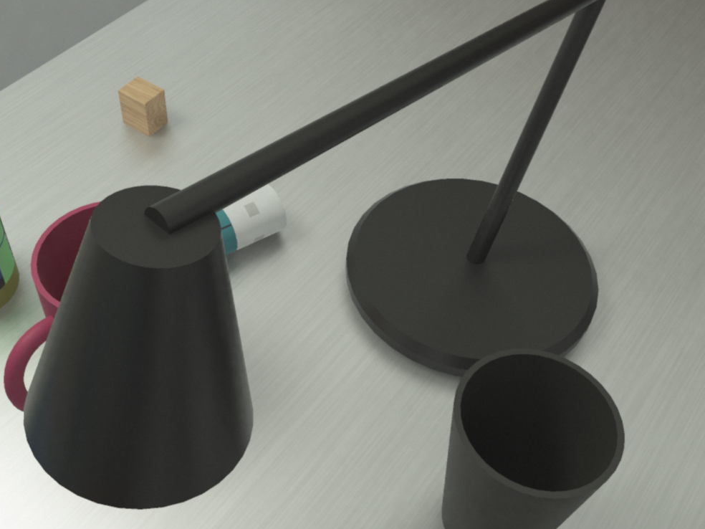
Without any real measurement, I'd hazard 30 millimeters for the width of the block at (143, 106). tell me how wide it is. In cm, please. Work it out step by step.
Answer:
Distance from the camera: about 63.1 cm
Edge pixels: (121, 110), (165, 103)
Size in the image = sqrt((165 - 121)^2 + (110 - 103)^2) = 45 px
Focal length: about 850 px
Real size = distance from the camera * size in the image / focal length = 63.1 * 45 / 850 = 3.3 cm
